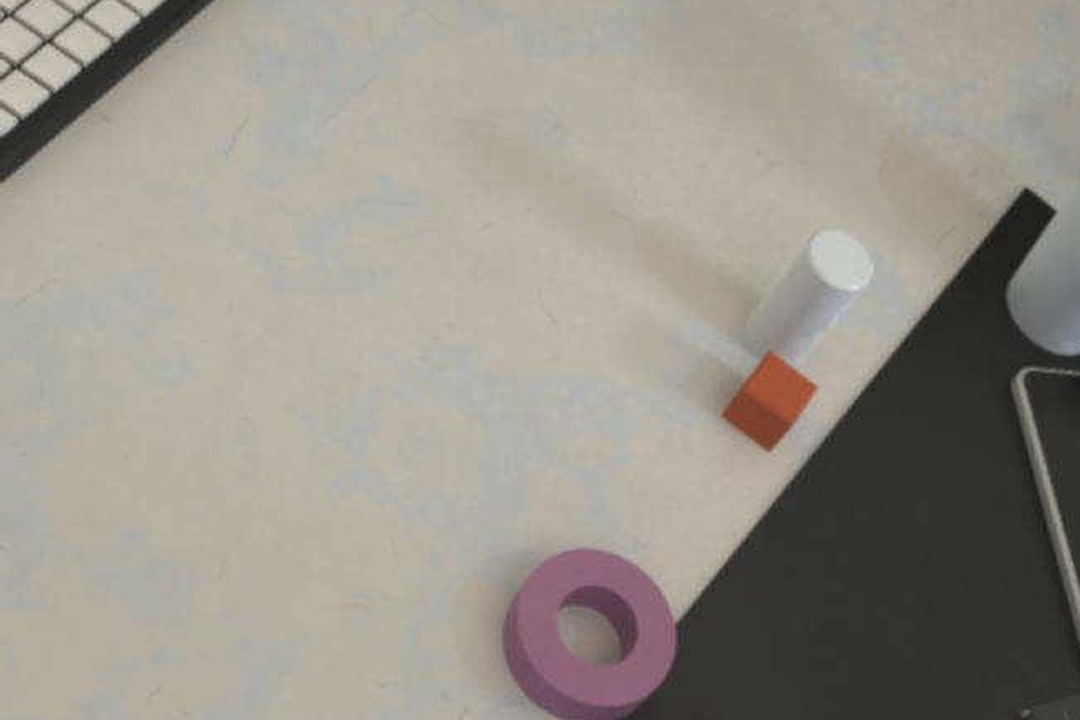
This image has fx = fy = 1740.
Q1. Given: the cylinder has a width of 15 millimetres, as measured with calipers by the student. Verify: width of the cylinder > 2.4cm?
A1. No.

